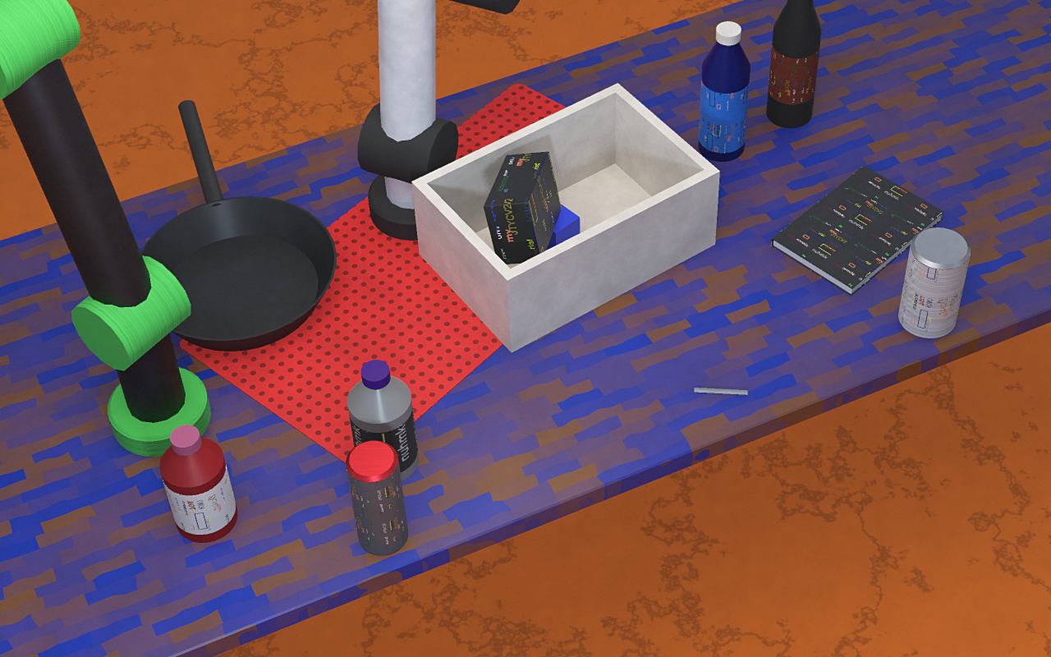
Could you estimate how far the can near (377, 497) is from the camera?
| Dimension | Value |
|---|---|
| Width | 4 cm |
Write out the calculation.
Physical size = 4.0 cm (given)
Endpoints: (352, 502), (403, 493)
Size in pixels = √((403 - 352)² + (502 - 493)²) = 52 px
Focal length ≈ 1790 px
Depth = focal length · physical size / size in pixels = 1790 · 4.0 / 52 = 137.7 cm
